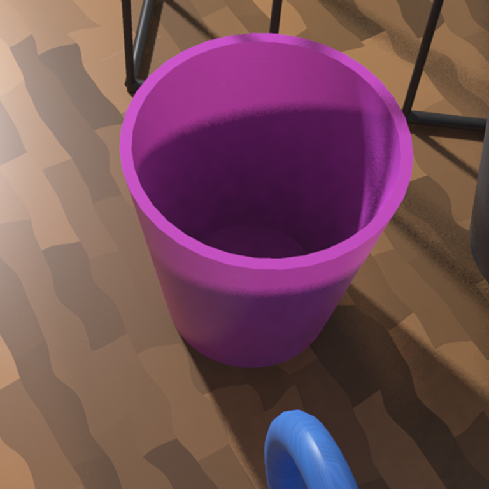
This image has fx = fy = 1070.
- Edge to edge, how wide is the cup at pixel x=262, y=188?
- 7.1 cm.
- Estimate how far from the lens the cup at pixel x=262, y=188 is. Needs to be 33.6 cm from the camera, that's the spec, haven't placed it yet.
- 33 cm.
